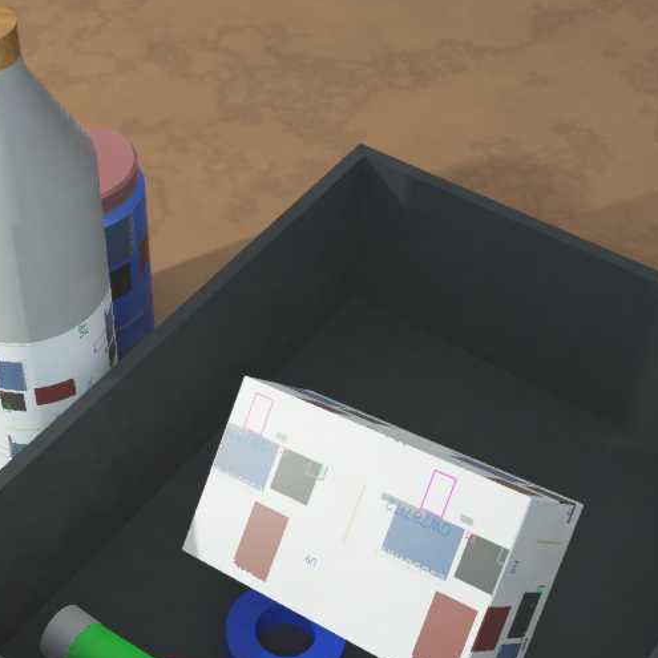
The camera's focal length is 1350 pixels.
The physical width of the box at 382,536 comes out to 0.101 m.
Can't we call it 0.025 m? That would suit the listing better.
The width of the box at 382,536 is 0.101 m.
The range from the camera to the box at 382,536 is 0.633 m.
